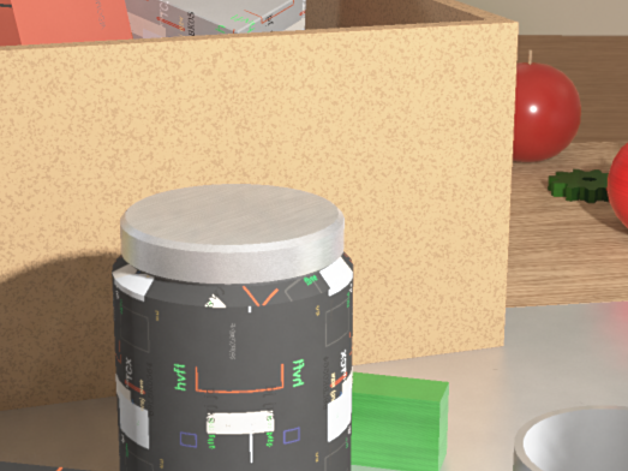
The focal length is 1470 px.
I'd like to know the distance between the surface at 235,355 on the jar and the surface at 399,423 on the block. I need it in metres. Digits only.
0.149
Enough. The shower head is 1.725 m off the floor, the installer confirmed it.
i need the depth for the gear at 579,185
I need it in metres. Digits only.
1.031
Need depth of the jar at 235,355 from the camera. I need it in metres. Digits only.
0.497
